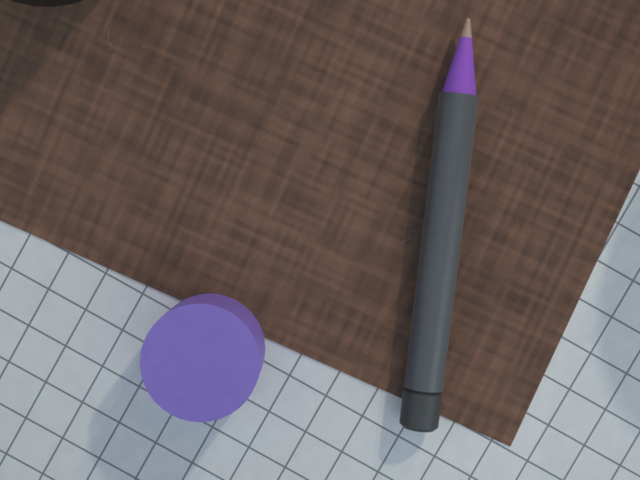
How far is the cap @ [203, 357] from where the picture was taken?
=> roughly 26.3 cm
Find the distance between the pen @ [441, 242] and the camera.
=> roughly 27.1 cm
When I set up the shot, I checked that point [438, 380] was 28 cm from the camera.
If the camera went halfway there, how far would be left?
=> 14 cm
